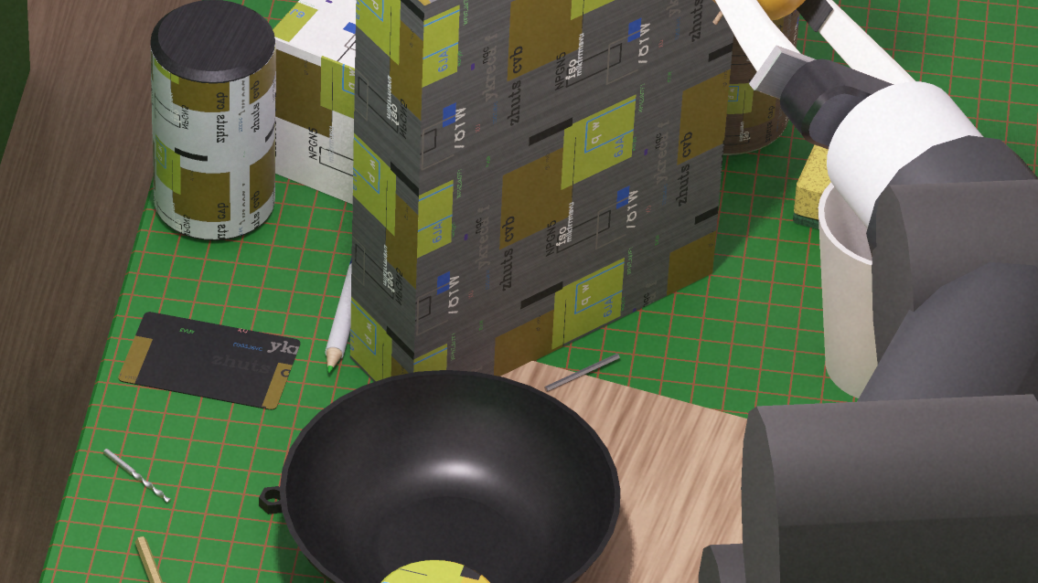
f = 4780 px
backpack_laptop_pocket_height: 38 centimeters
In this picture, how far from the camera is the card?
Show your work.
Actual size: about 8.6 cm
Edges: (131, 345), (288, 375)
Size in the image = sqrt((288 - 131)^2 + (375 - 345)^2) = 160 px
Distance from the camera = focal length * actual size / size in the image = 4780 * 8.6 / 160 = 256.9 cm
